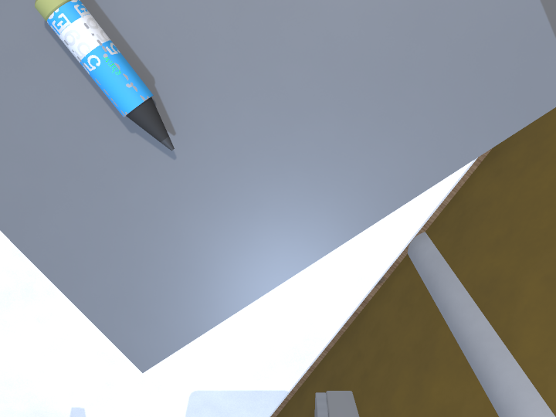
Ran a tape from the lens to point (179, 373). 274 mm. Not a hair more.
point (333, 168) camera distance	233 mm.
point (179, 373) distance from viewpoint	274 mm.
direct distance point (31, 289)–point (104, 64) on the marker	127 mm.
